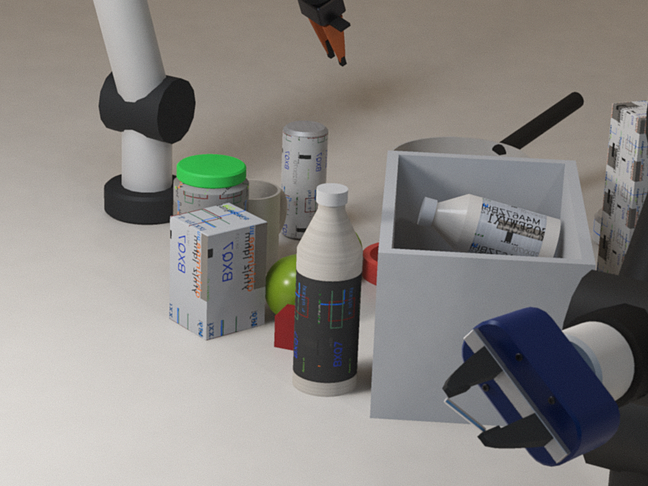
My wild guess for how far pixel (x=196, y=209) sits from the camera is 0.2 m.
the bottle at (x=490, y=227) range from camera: 2 m
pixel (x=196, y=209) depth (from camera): 2 m
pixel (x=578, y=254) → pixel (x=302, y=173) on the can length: 0.5 m
